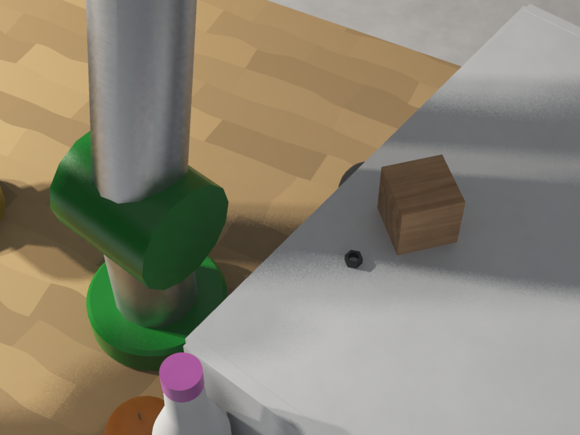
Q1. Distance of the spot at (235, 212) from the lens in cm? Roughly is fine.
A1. 108 centimetres from the camera.

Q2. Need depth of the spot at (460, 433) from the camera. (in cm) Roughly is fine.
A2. Depth: 71 centimetres.

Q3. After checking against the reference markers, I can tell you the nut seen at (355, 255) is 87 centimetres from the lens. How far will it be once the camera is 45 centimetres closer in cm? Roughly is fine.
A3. That would be 42 centimetres.

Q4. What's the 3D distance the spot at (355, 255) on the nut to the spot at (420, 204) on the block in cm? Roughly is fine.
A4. It comes to 8 centimetres.

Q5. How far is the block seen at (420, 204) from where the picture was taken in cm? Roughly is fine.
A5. 84 centimetres.

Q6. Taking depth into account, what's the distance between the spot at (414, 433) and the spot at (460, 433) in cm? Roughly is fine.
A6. Straight line: 3 centimetres.

